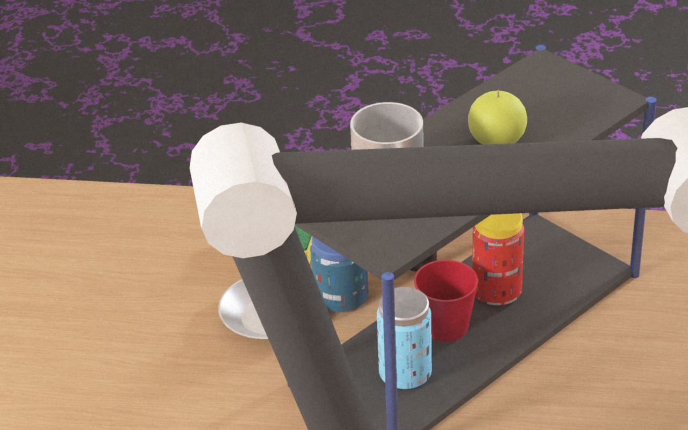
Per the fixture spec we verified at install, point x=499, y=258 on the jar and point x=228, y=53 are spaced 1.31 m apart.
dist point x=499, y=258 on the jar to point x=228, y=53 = 1.31 m
